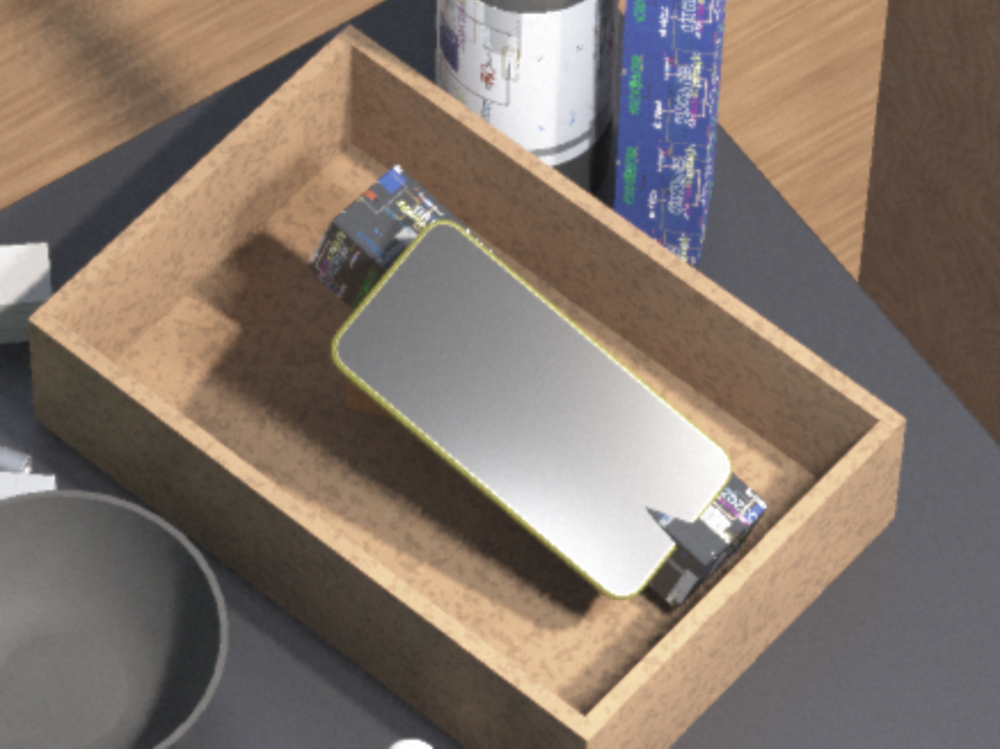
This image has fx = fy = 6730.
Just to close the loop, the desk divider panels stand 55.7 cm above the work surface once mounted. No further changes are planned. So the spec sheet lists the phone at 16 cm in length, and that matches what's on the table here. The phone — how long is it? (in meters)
0.16 metres.
